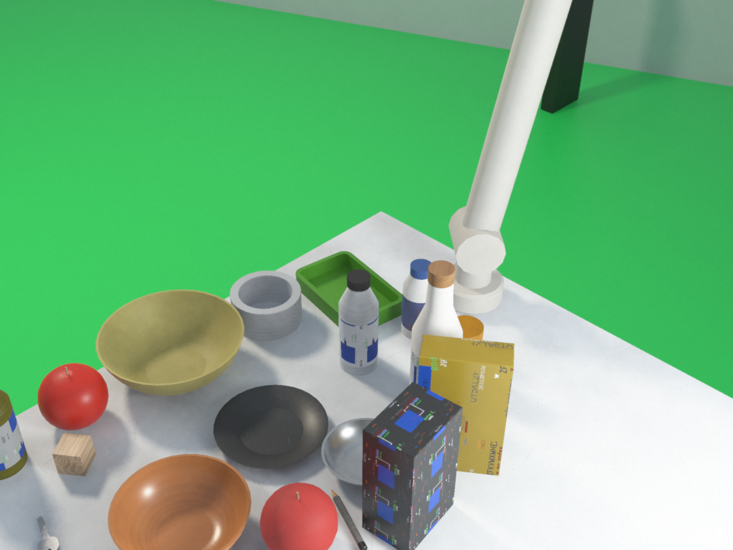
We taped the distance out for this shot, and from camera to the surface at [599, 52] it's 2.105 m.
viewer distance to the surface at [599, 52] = 2.105 m.
